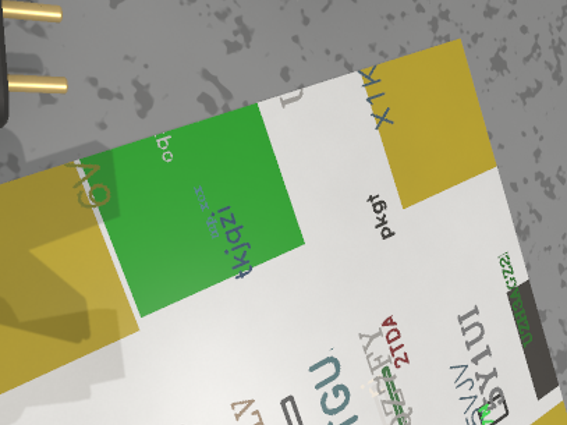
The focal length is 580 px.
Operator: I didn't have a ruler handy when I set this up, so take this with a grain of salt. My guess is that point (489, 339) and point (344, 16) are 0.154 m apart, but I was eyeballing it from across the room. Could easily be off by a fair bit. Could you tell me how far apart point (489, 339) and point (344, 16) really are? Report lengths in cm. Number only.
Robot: 13.8
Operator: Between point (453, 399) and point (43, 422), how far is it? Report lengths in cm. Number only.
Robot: 15.3
